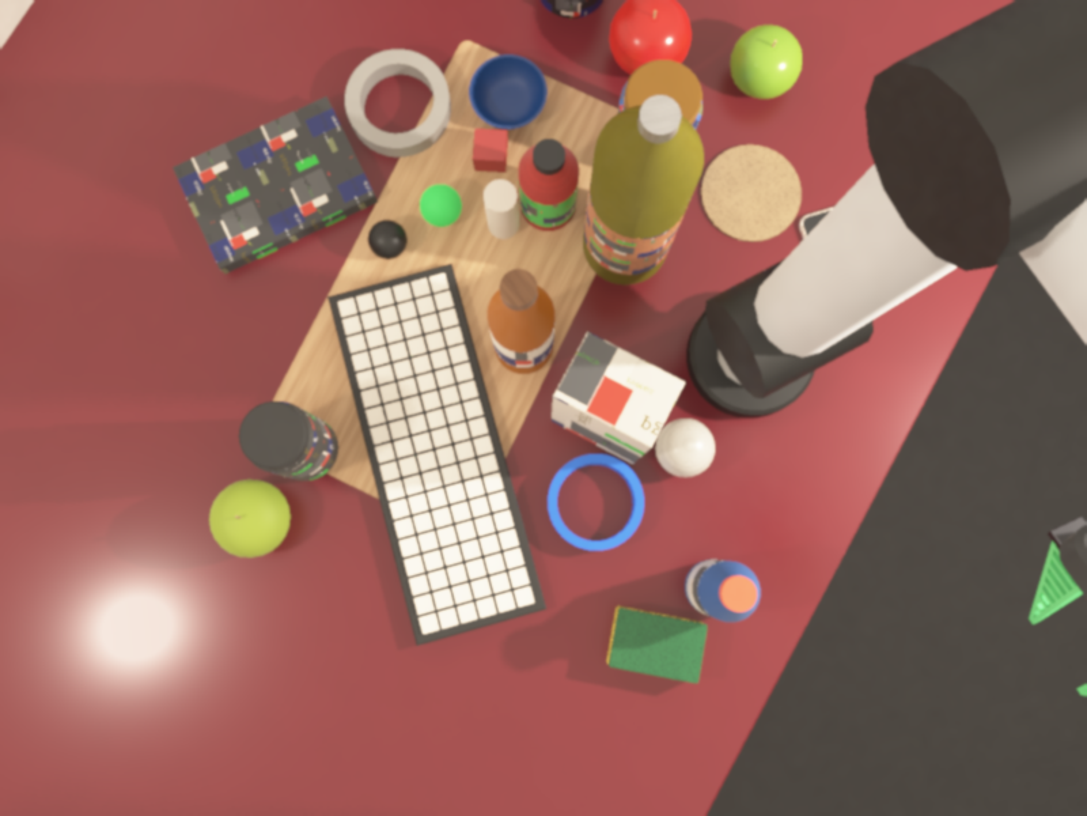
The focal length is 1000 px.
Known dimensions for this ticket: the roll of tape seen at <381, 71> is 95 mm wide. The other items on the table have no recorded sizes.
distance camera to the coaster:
926 mm
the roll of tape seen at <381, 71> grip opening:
95 mm
